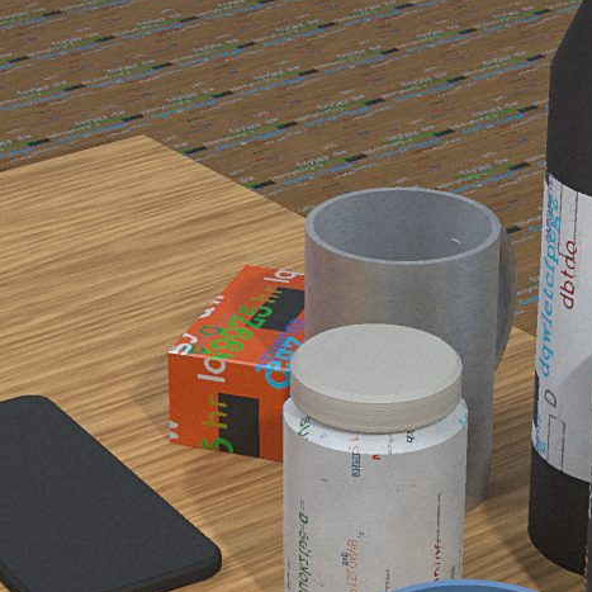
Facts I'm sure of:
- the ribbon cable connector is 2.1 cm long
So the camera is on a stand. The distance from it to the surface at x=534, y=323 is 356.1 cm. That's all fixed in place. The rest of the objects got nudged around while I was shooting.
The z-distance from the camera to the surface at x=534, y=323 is 356.1 cm.
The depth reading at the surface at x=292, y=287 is 124.5 cm.
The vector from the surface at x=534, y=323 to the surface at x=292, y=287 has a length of 234.4 cm.
